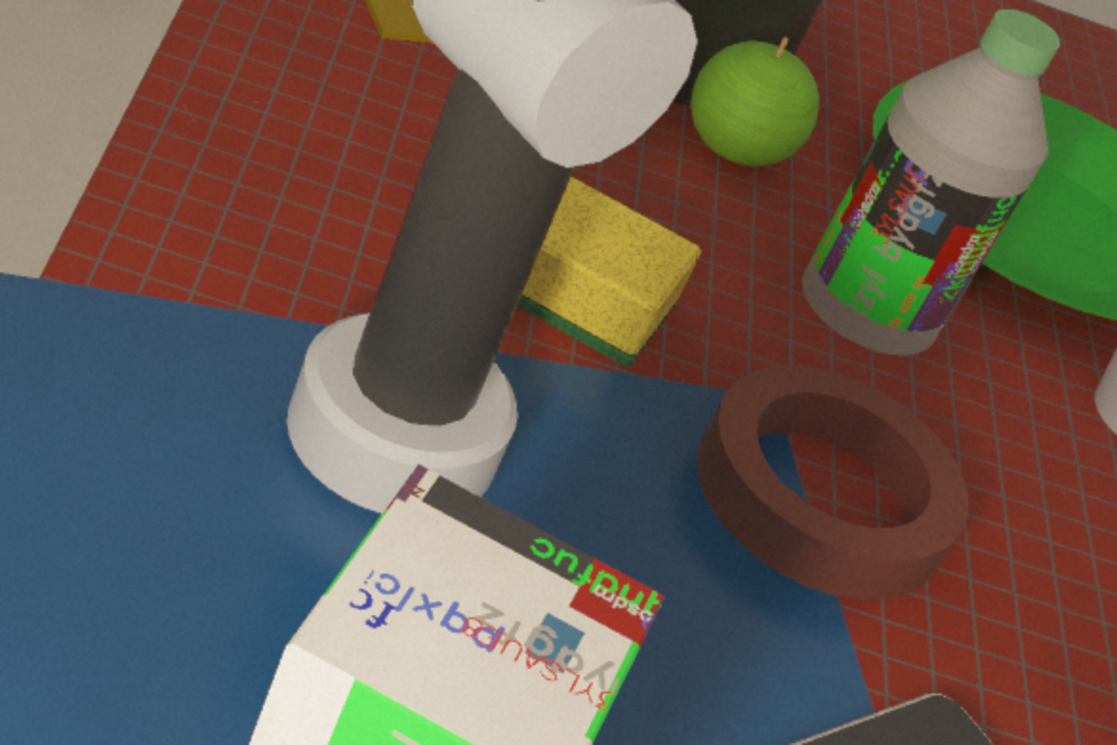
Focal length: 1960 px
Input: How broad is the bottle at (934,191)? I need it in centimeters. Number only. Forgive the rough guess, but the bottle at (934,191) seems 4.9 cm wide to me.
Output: 6.7
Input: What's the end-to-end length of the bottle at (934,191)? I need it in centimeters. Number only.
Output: 16.3
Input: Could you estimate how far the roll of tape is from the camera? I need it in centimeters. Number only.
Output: 75.5
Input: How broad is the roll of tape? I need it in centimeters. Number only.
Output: 10.6
